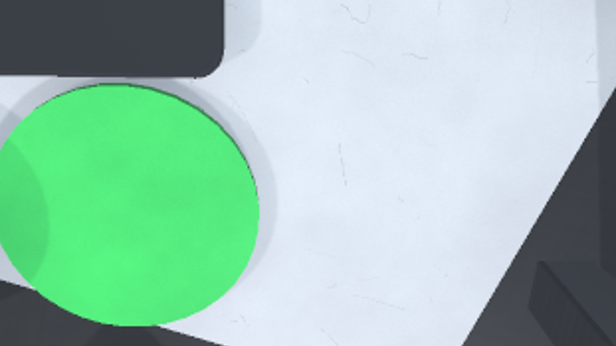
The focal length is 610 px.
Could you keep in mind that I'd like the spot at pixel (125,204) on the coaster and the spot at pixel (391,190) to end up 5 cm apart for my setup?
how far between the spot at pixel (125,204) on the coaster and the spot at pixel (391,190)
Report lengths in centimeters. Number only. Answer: 10.1
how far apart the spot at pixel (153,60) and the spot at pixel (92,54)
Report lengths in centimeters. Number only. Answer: 2.1
